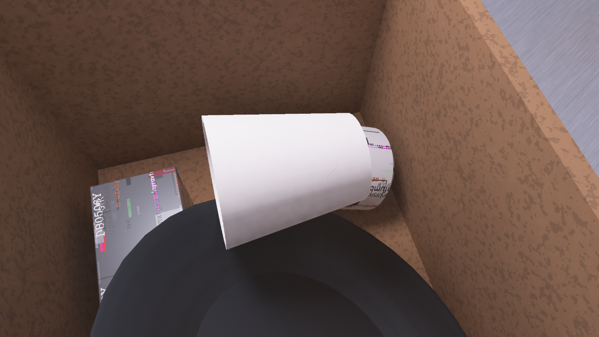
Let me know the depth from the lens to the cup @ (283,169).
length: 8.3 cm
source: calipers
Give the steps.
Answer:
Physical size: about 8.3 cm (given)
Opposite edges: (212, 182), (369, 154)
Size in the image = sqrt((369 - 212)^2 + (182 - 154)^2) = 159 px
Focal length: about 440 px
Depth = focal length * physical size / size in the image = 440 * 8.3 / 159 = 23.0 cm
